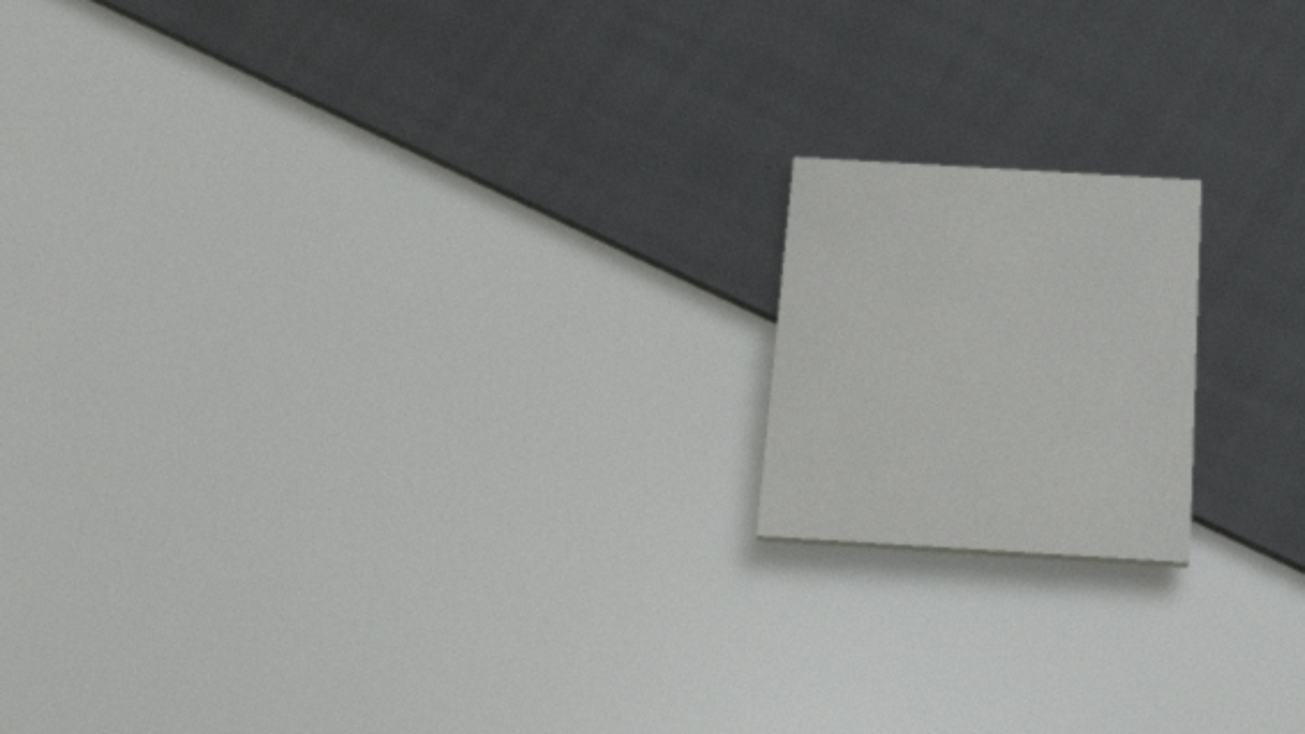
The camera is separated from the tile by 39 cm.
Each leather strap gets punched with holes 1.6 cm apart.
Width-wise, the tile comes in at 6 cm.
